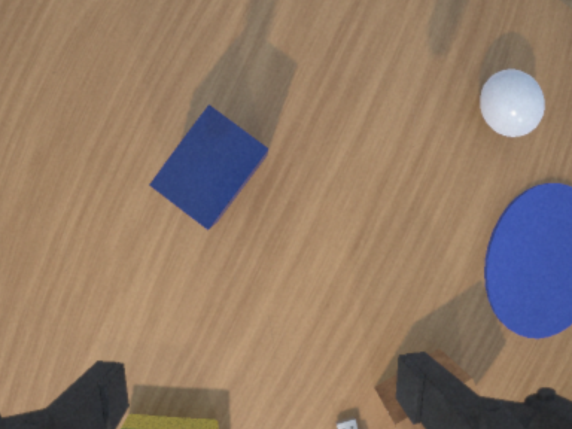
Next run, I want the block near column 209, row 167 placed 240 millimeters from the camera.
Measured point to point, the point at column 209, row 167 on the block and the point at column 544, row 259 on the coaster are 219 millimeters apart.
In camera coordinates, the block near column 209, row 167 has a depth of 195 millimeters.
